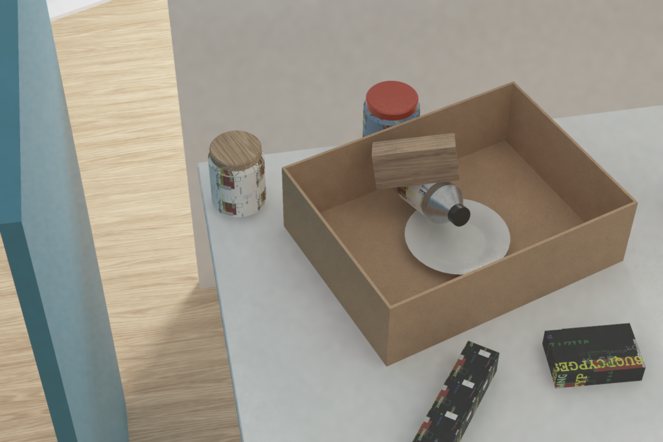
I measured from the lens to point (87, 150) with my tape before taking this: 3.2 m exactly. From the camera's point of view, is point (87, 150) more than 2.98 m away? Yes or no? yes
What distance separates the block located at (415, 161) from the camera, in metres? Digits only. 1.97
